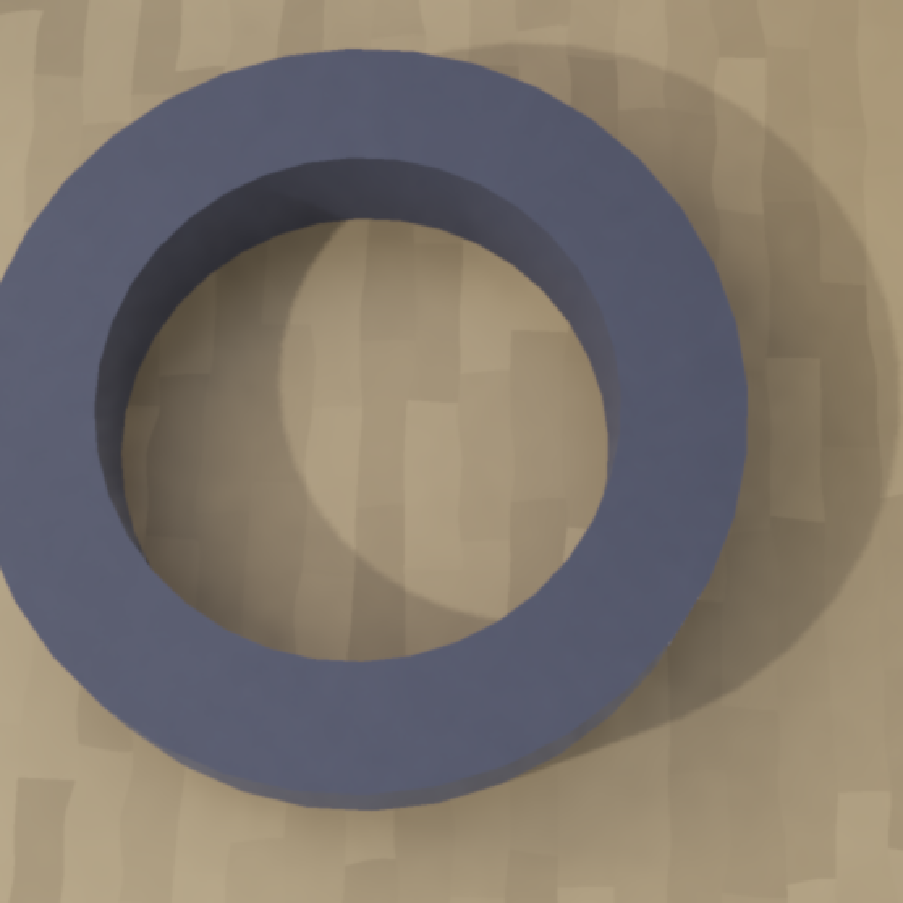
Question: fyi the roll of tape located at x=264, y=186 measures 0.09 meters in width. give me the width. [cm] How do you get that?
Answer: Real size = 9.0 cm (as stated)
No estimate is needed, so the answer is 9.0 cm.
